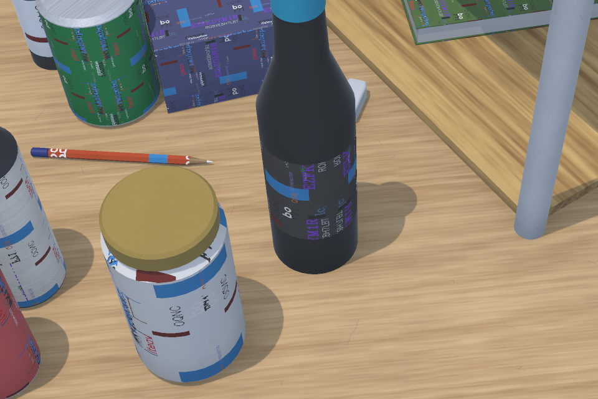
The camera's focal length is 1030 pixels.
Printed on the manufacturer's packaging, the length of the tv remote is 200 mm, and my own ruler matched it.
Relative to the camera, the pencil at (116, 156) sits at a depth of 777 mm.
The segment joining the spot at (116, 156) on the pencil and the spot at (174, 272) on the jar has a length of 233 mm.
